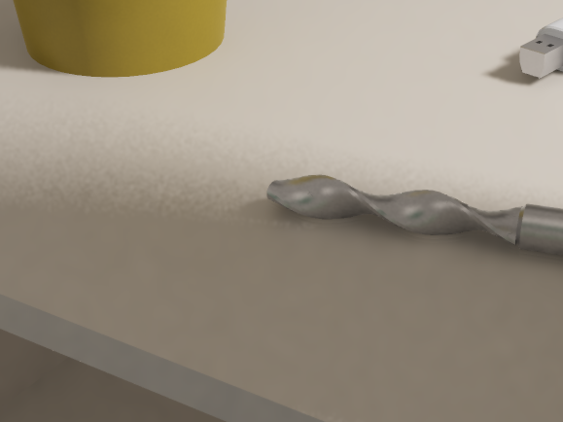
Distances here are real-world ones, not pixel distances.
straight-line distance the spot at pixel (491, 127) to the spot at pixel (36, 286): 12 cm.
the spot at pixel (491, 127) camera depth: 30.2 cm.
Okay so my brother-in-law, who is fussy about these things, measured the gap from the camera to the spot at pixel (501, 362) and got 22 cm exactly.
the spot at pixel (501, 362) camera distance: 22 cm.
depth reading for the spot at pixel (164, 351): 22.6 cm.
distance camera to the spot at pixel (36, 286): 24.7 cm.
